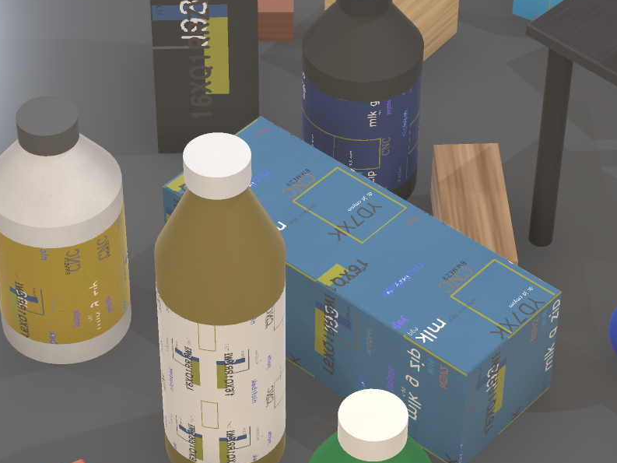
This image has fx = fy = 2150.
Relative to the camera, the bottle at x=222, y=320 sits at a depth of 0.972 meters.
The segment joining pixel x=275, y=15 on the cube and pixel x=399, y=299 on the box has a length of 0.303 meters.
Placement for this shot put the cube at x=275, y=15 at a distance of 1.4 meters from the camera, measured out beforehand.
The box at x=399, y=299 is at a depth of 1.133 meters.
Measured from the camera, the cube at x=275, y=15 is 1.4 meters away.
